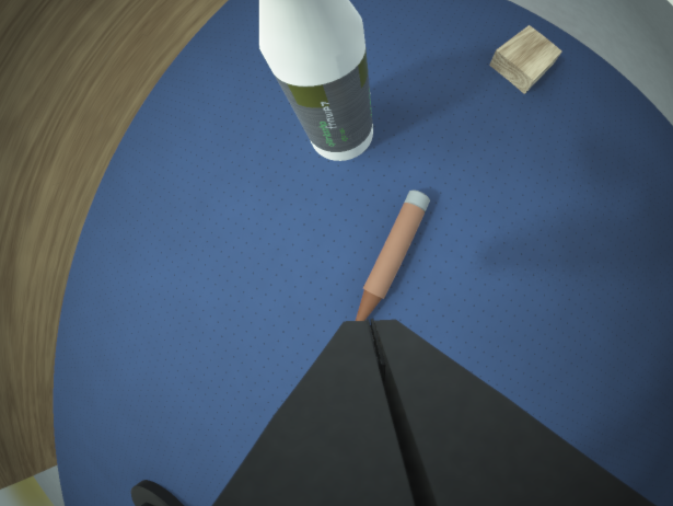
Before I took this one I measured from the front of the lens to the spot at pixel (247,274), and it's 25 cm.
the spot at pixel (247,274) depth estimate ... 25 cm
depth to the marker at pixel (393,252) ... 21 cm
